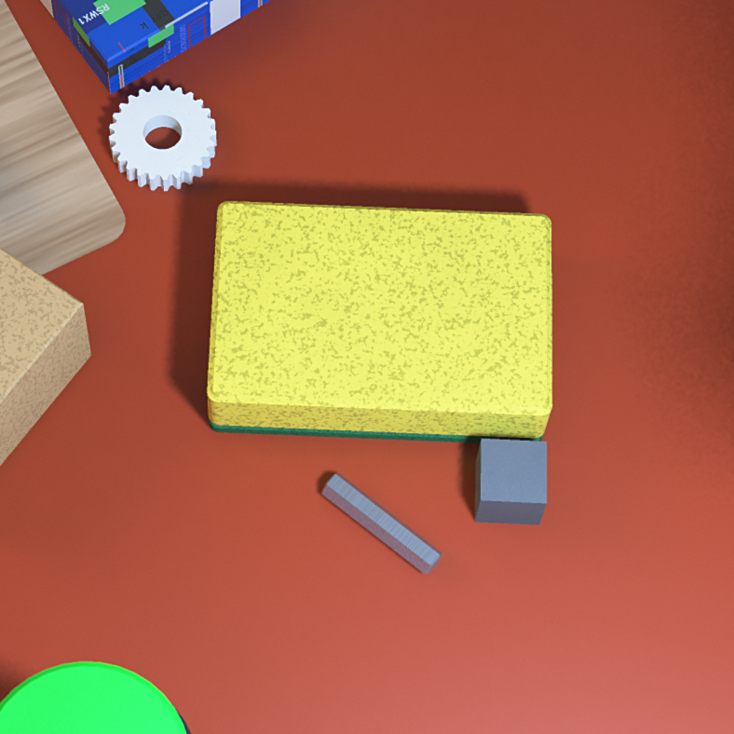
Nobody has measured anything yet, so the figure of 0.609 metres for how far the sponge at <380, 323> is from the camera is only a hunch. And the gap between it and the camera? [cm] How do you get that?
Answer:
True size ~ 11.4 cm
Endpoints: (211, 316), (551, 330)
Apparent size = sqrt((551 - 211)**2 + (330 - 316)**2) = 340 px
Focal length ~ 2410 px
Distance = focal length * true size / apparent size = 2410 * 11.4 / 340 = 80.8 cm
